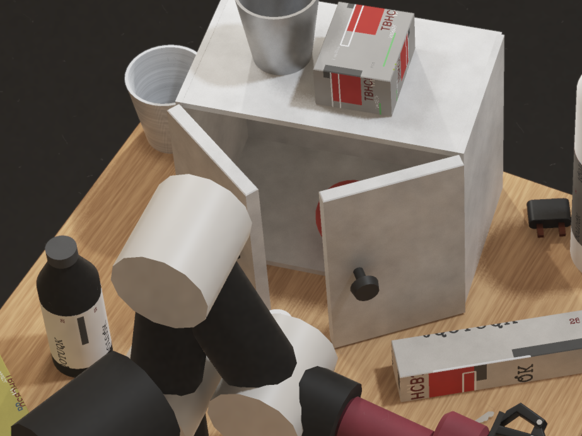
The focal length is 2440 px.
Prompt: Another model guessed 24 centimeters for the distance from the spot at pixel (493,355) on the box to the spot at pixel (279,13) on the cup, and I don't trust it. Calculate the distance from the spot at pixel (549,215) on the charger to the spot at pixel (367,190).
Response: 31 centimeters

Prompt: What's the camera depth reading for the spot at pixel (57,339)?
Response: 235 centimeters

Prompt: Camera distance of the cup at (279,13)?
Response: 235 centimeters

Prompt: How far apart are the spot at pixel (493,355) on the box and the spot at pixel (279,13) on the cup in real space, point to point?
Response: 39 centimeters

